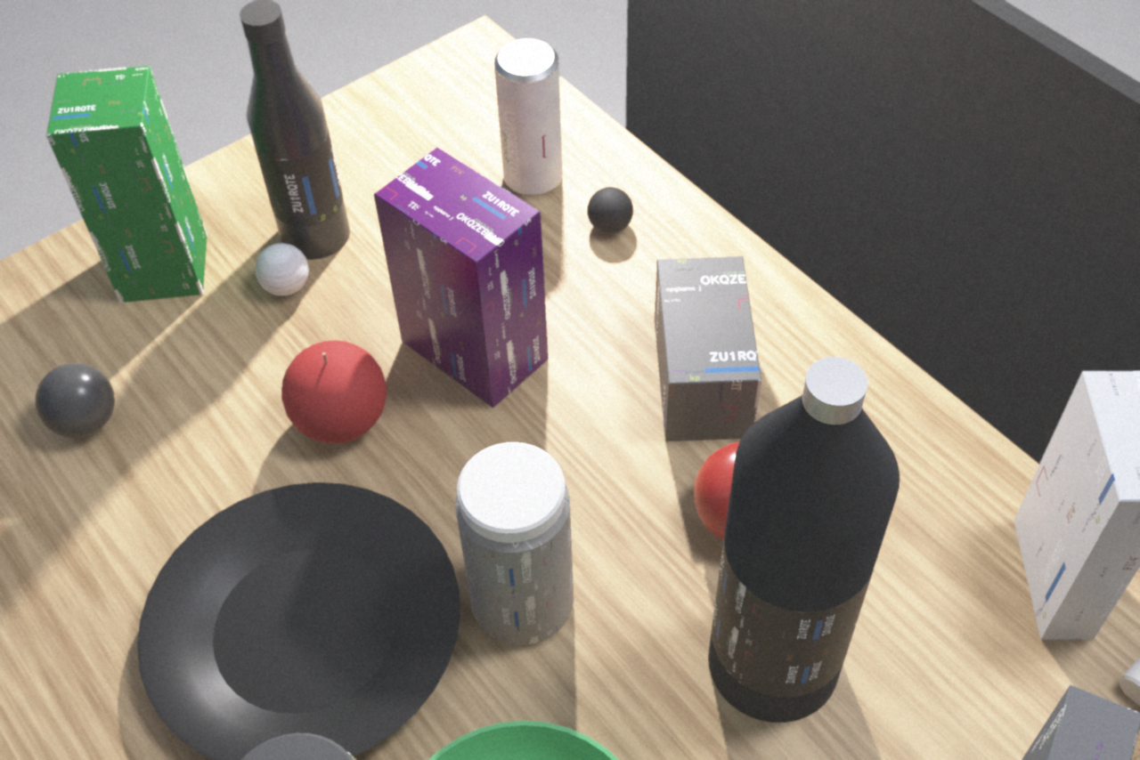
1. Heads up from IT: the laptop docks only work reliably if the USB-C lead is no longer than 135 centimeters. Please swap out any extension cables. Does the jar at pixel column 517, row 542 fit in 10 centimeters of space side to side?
yes
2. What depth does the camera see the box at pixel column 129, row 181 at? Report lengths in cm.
It's roughly 100 centimeters from the lens.
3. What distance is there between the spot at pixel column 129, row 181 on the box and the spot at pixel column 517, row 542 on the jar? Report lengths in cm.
Looks like 44 centimeters.
